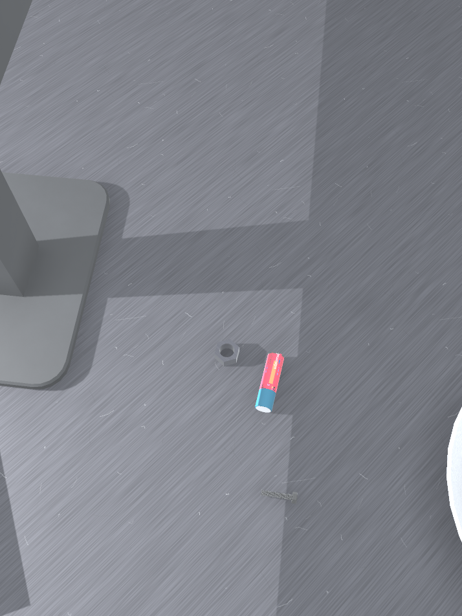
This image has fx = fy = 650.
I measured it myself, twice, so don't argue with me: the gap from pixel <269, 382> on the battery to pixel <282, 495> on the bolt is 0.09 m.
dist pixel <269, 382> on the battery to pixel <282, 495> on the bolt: 0.09 m
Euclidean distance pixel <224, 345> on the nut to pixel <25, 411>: 0.17 m
